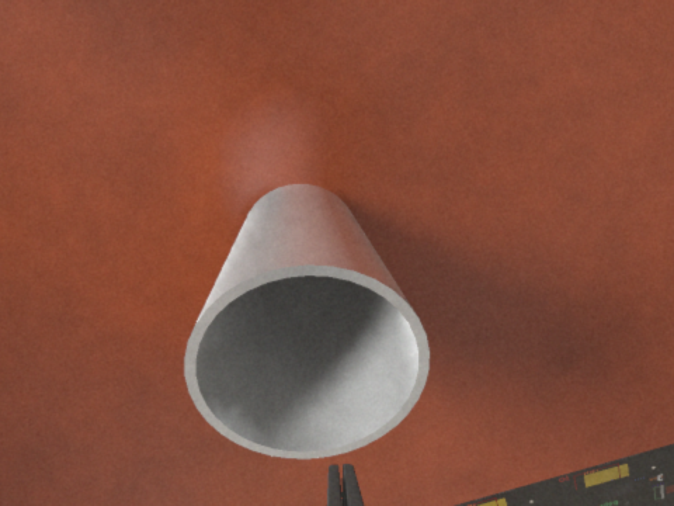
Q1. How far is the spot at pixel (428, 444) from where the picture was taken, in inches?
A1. That's 11.3 inches.

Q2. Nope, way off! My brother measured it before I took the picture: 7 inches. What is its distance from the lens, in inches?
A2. I'll go with the given 7 inches.

